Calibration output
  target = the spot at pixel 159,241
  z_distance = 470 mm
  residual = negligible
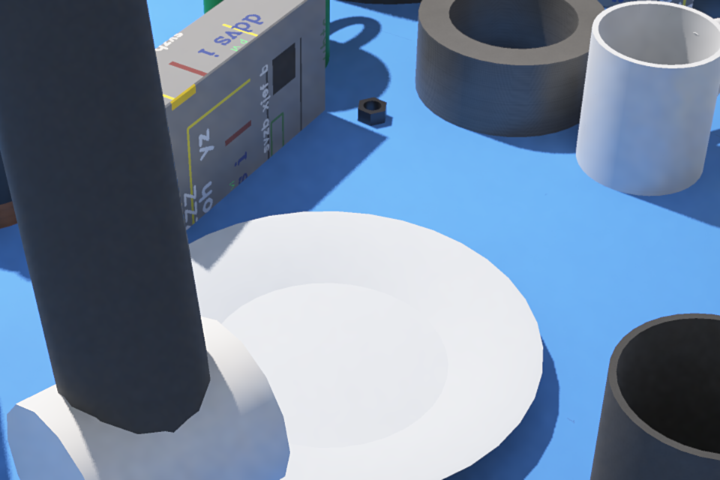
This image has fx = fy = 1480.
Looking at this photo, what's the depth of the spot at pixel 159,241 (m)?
0.47m
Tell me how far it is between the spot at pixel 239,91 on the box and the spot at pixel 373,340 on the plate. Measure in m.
0.163m
